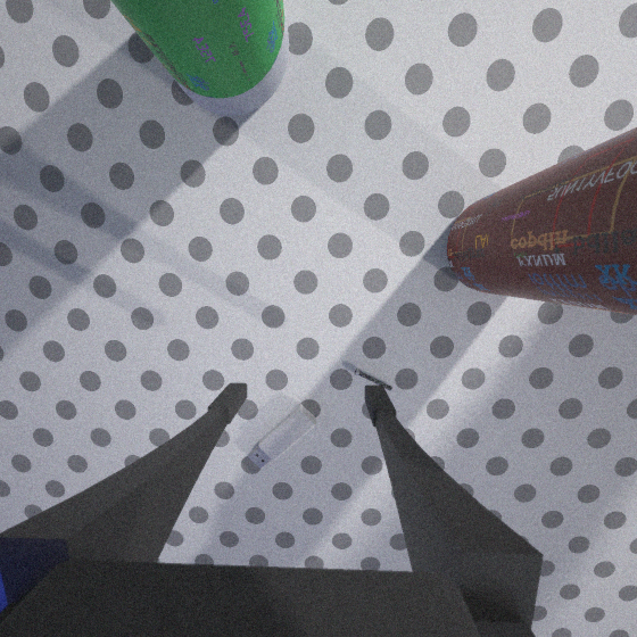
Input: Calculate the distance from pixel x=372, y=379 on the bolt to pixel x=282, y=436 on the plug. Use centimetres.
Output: 6.8 centimeters
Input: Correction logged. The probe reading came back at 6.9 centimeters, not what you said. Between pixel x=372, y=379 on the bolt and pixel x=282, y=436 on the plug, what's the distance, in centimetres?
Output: 6.9 centimeters
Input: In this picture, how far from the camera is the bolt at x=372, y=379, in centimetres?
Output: 16.8 centimeters
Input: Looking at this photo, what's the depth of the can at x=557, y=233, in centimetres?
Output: 7.9 centimeters
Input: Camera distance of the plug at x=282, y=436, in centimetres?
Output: 17.2 centimeters
